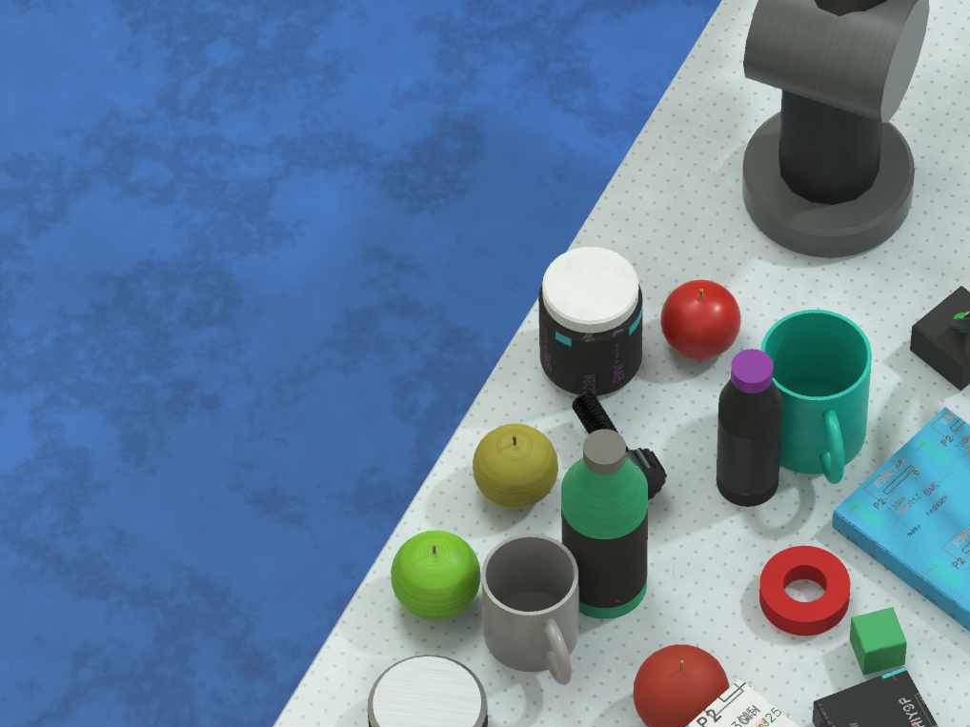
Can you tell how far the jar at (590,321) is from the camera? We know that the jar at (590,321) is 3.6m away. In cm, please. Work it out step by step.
Distance ≈ 360.0 cm (given)
So the depth is 360.0 cm.
